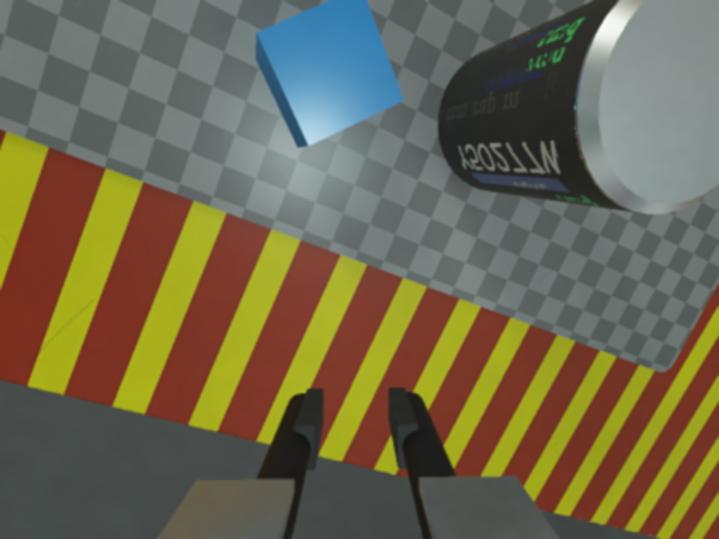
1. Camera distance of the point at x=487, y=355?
The point at x=487, y=355 sits 0.275 meters from the camera.
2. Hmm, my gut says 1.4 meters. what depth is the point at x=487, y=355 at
The point at x=487, y=355 is at a depth of 0.275 meters.
